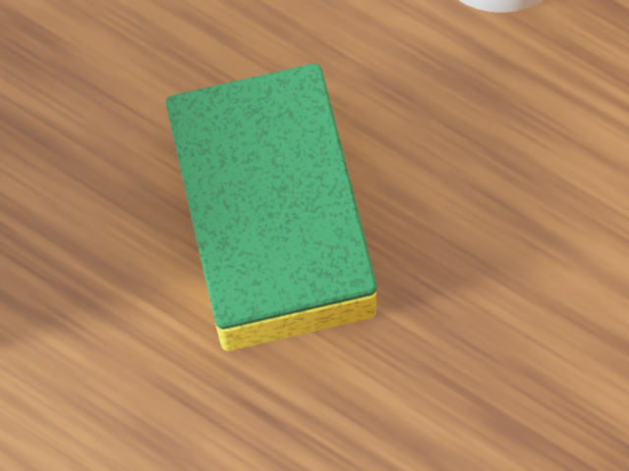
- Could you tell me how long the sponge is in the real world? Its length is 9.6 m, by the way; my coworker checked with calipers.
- I think there's been a mix-up: it looks like 9.6 centimetres, not 9.6 m.
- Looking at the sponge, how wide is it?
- 5.9 centimetres
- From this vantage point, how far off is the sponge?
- Looks like 74.1 centimetres.
